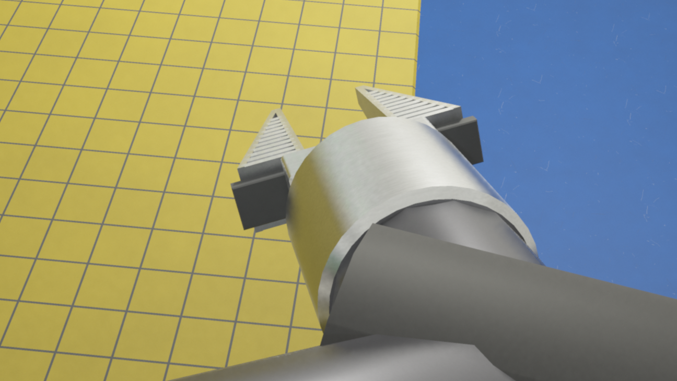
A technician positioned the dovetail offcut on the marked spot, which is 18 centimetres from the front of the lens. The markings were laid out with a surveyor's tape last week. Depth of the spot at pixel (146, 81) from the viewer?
60.2 centimetres

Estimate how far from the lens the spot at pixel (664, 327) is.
19.7 centimetres

